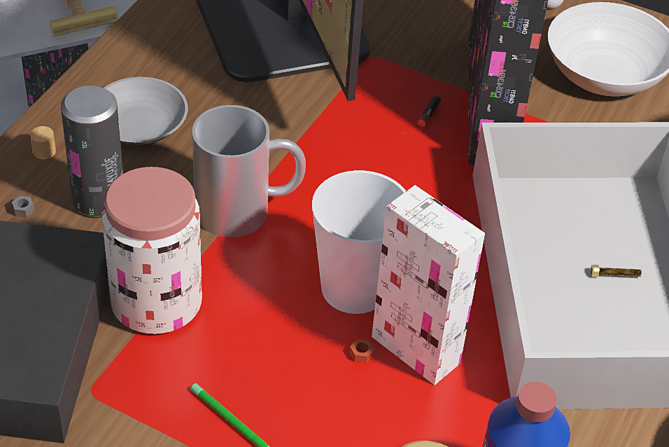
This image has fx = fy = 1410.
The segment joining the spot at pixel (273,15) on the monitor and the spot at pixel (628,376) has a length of 63 cm.
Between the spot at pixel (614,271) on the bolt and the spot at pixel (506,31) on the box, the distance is 26 cm.
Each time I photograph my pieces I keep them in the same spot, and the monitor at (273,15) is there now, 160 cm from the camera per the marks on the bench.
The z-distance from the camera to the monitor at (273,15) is 160 cm.
